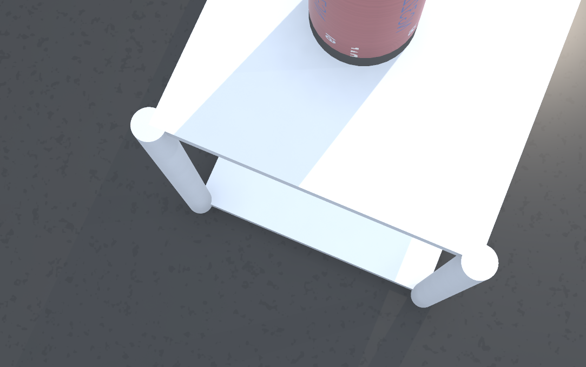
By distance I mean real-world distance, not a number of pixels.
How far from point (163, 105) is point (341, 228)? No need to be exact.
28 cm
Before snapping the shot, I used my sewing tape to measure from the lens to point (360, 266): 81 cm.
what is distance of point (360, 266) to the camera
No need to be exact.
81 cm
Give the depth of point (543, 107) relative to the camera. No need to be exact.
85 cm
